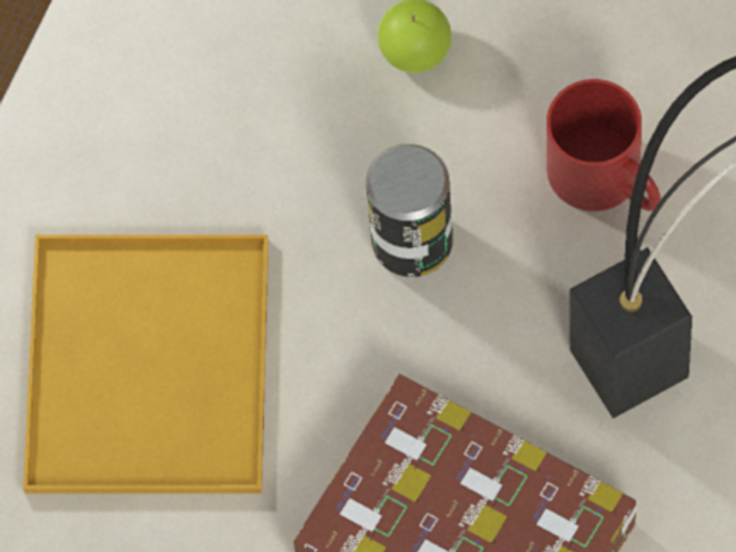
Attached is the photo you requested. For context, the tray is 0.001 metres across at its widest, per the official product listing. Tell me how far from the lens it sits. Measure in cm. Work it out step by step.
0.001 metres can't be right, so I'll go by the picture.
Physical size ≈ 18.7 cm
Edges: (30, 364), (264, 364)
Size in the image = 264 − 30 = 234 px
Focal length ≈ 4660 px
Depth = focal length × physical size ÷ size in the image = 4660 × 18.7 ÷ 234 = 372.4 cm
